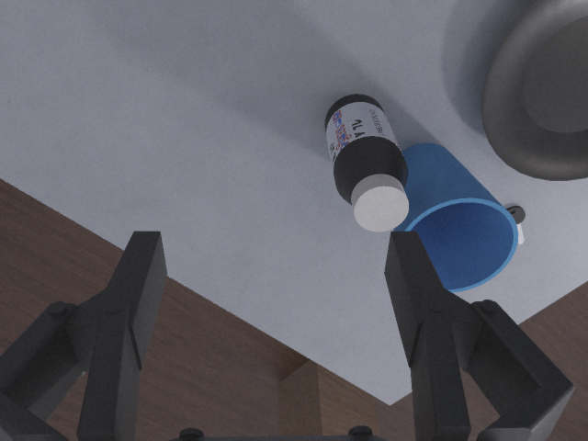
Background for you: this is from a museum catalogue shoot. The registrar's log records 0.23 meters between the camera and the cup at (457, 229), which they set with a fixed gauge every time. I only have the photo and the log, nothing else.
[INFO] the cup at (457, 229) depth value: 0.23 meters
